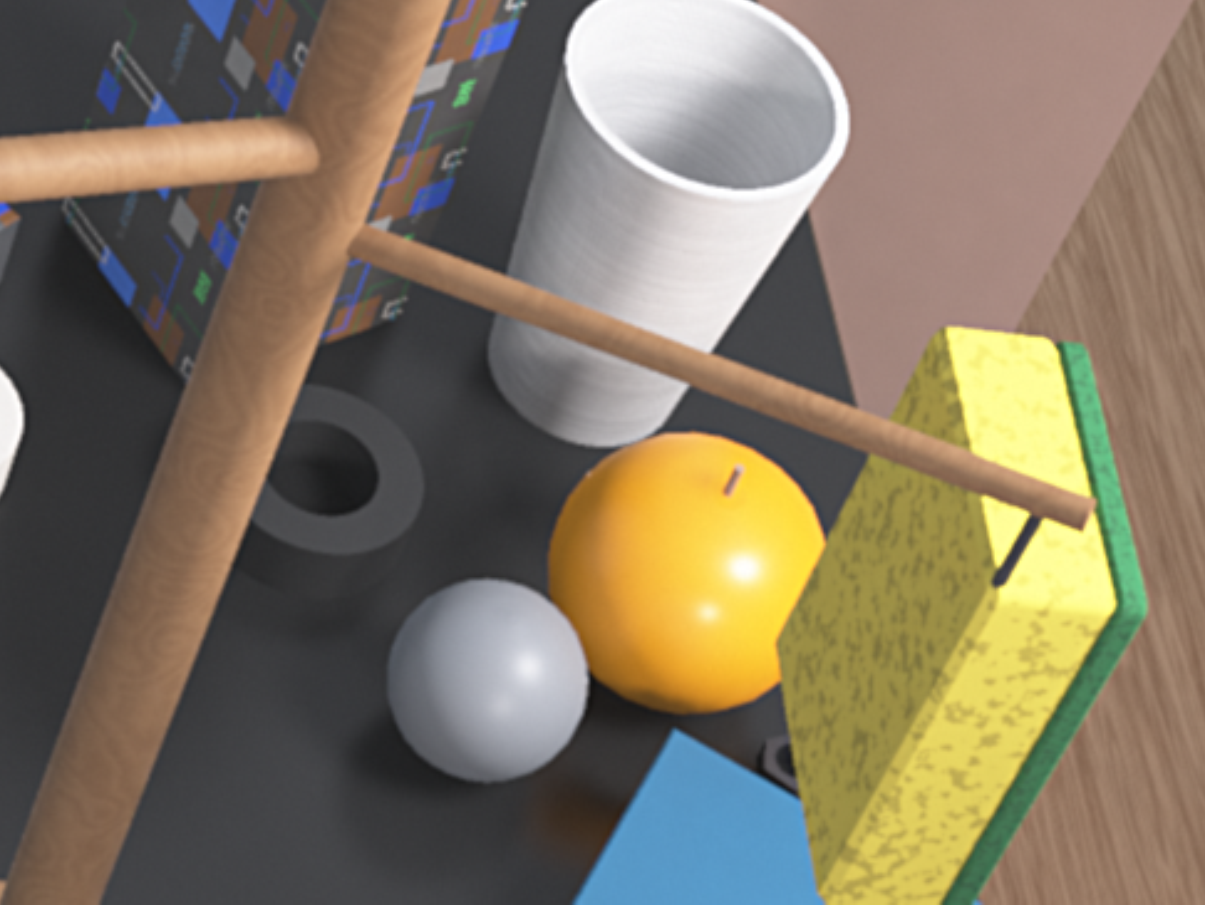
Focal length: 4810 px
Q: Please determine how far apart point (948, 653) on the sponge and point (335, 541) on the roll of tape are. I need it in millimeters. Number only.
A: 373
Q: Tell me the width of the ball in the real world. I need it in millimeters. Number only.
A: 49
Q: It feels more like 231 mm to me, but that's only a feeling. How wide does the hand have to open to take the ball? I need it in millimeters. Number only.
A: 49
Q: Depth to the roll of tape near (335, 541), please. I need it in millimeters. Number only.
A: 1237
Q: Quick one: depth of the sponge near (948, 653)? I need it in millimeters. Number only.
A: 880
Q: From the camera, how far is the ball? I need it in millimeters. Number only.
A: 1184
